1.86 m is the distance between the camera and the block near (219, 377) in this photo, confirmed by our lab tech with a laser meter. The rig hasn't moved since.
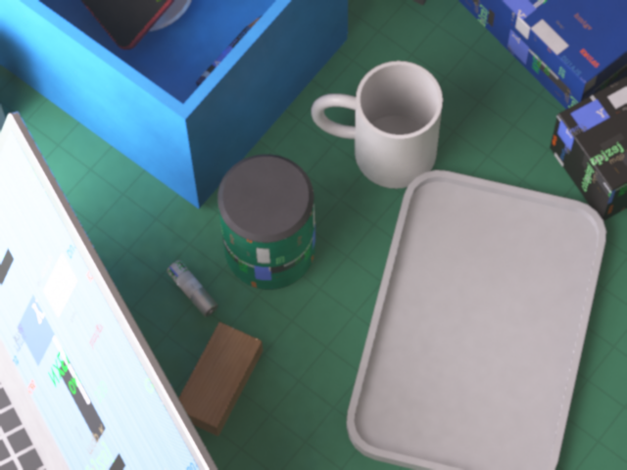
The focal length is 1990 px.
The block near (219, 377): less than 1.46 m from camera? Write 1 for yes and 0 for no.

0

